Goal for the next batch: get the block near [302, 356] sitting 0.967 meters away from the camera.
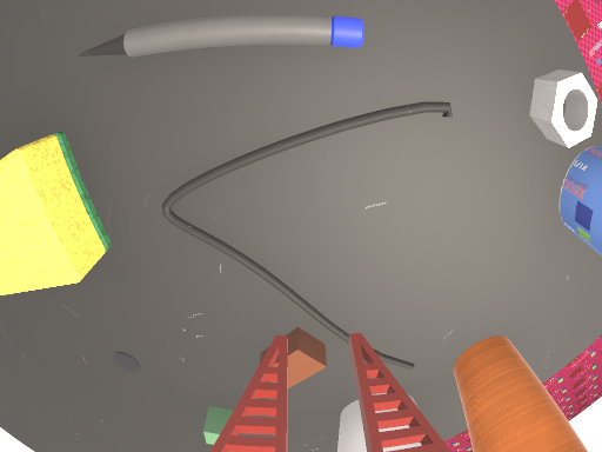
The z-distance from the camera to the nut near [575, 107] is 0.104 meters.
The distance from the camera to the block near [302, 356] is 0.159 meters.
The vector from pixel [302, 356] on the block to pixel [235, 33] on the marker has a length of 0.155 meters.
